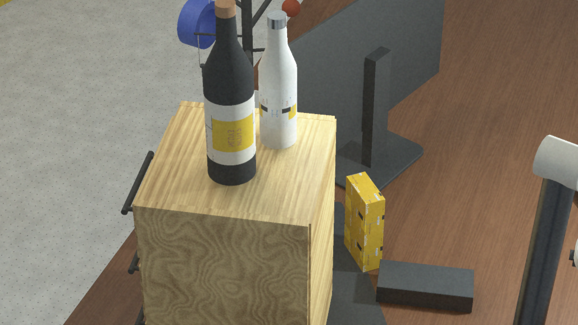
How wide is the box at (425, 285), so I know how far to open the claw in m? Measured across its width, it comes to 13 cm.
0.13 m wide.

